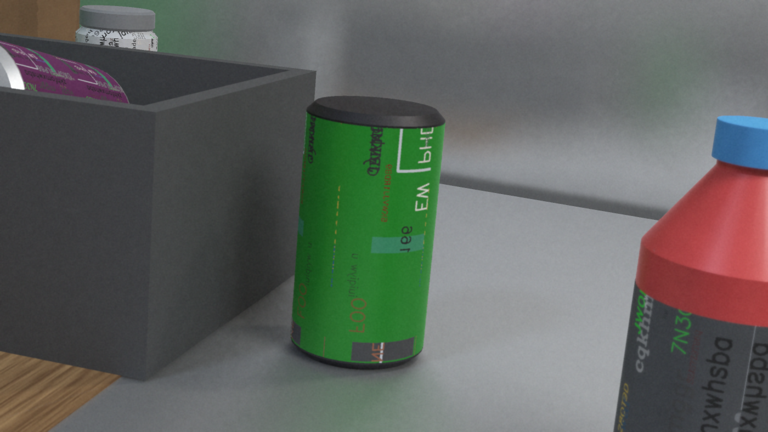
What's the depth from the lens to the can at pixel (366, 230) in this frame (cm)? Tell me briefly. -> About 52.4 centimeters.
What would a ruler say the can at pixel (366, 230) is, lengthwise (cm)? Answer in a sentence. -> It comes to about 13 centimeters.
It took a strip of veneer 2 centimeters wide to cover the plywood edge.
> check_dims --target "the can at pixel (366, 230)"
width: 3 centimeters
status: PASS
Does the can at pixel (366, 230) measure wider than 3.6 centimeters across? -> no
